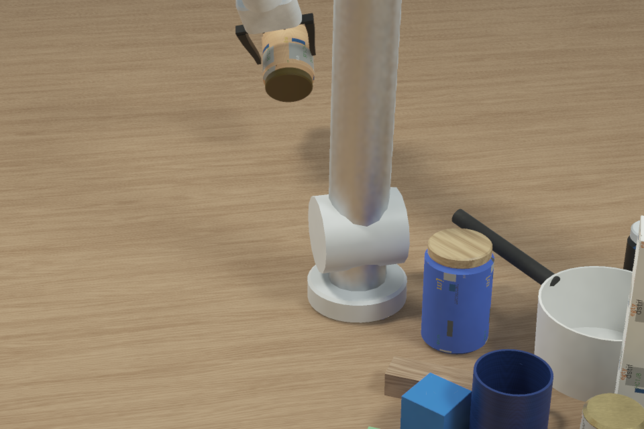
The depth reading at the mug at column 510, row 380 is 51 in.
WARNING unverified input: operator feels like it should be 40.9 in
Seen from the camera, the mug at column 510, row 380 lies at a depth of 51 in.
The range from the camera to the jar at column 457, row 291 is 54.9 in.
